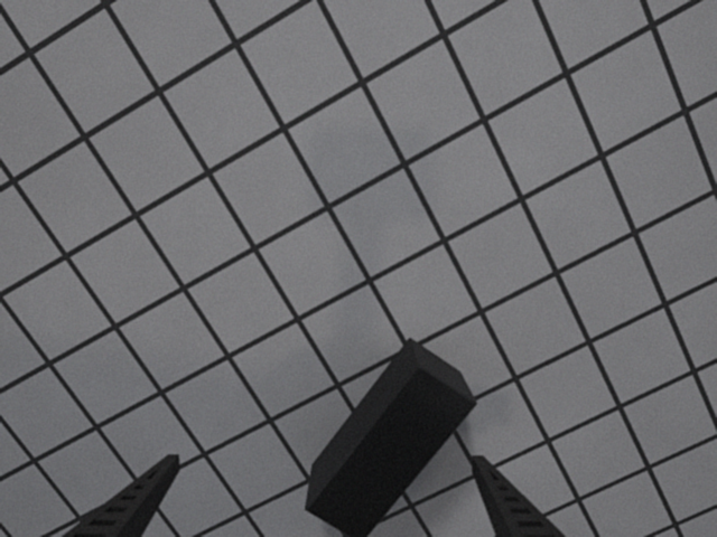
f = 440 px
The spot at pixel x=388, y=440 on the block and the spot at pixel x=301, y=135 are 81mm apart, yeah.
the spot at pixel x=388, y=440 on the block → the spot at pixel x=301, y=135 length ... 81mm
